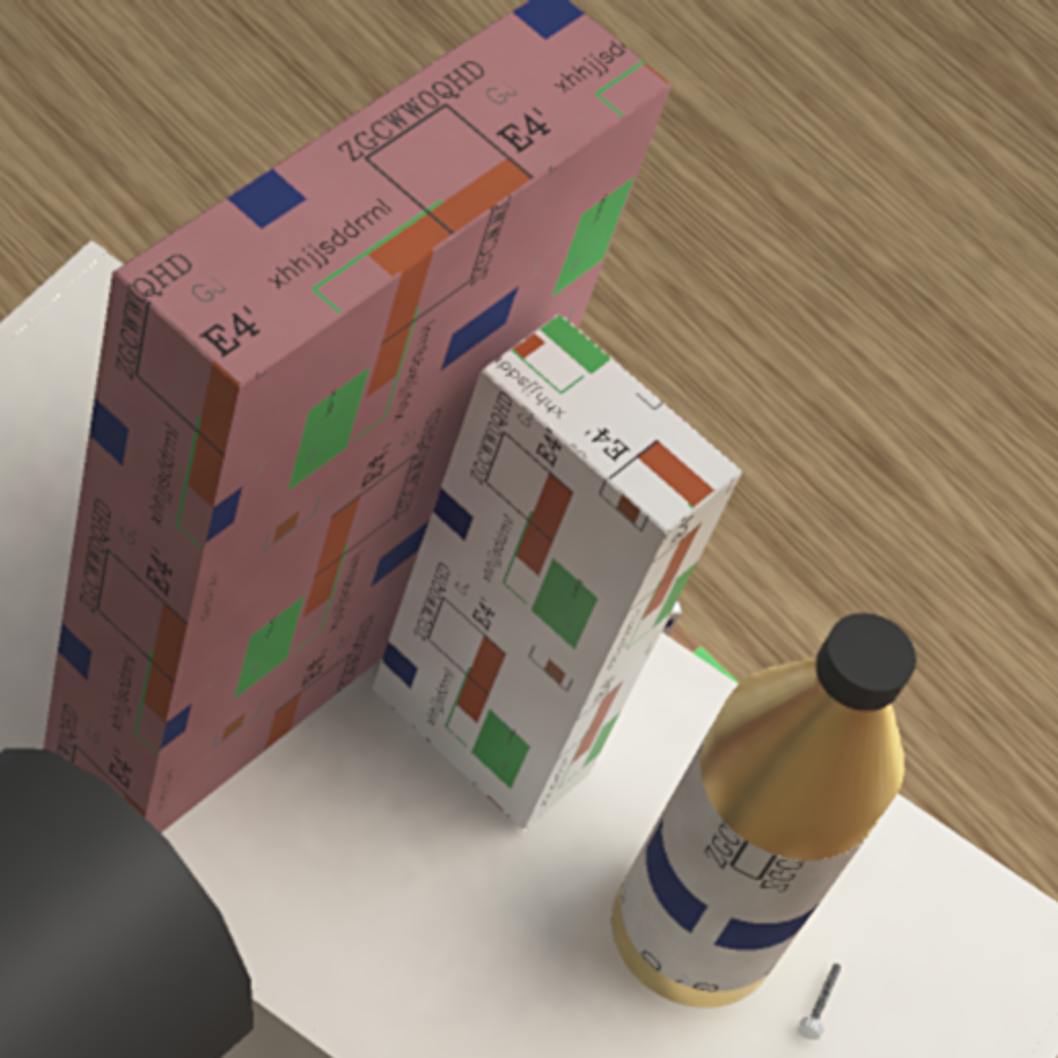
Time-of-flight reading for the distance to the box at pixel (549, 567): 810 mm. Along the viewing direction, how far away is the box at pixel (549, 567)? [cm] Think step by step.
Depth = 81.0 cm, as given
No estimate is needed, so the answer is 81.0 cm.
